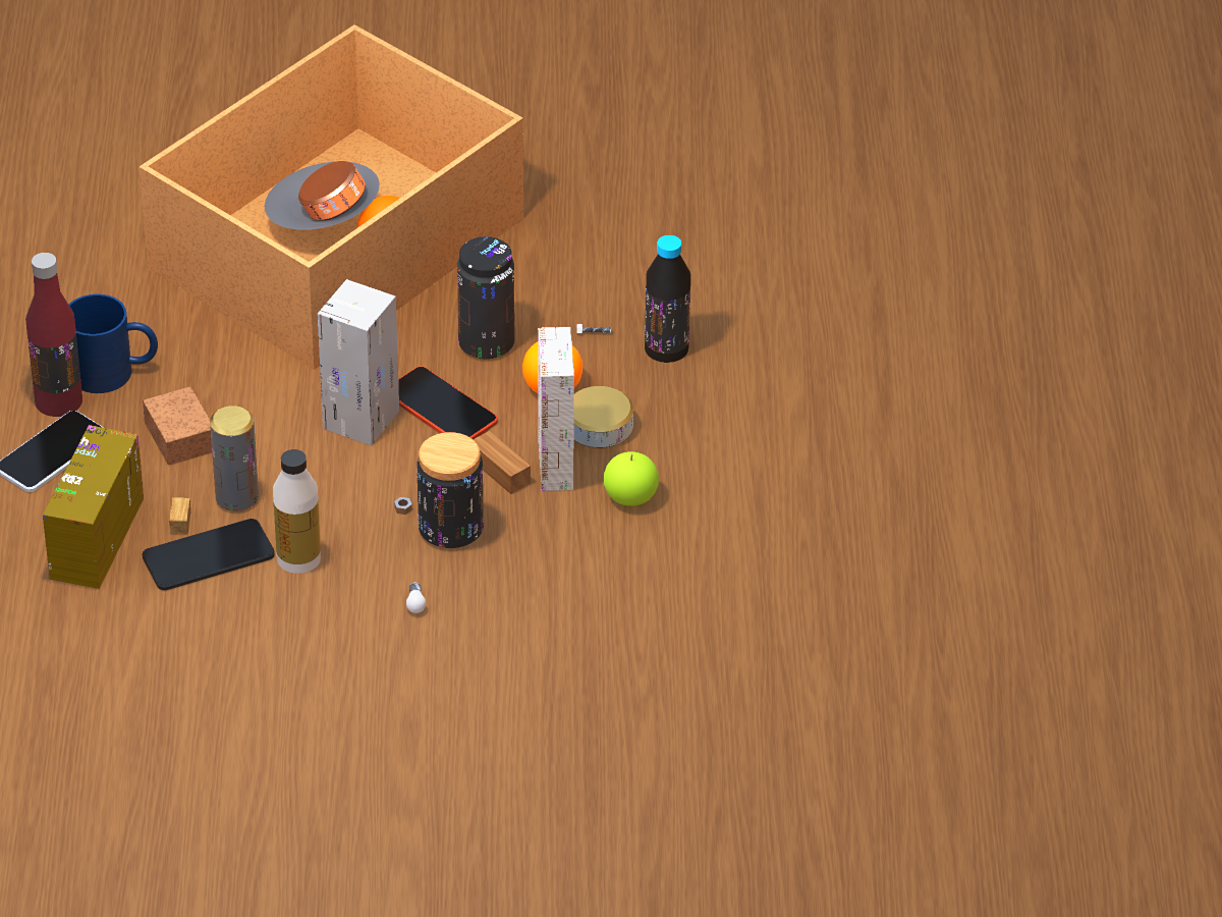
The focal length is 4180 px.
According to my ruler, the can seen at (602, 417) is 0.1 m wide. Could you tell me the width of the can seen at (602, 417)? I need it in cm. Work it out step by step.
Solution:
True size = 10.0 cm (from the question)
Answer: 10.0 cm
